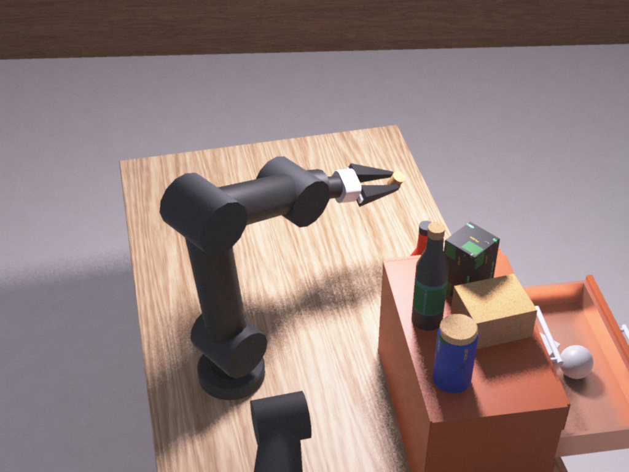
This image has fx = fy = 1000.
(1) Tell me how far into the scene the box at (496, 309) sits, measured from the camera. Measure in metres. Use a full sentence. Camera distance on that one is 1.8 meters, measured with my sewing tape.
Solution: The distance between the lens and the box at (496, 309) is 1.8 meters.
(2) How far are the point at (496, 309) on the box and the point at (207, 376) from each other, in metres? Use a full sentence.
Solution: The direct distance between the point at (496, 309) on the box and the point at (207, 376) works out to 0.63 meters.
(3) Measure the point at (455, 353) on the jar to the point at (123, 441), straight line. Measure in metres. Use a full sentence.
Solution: In the real scene, the point at (455, 353) on the jar and the point at (123, 441) are separated by 1.57 meters, point to point.
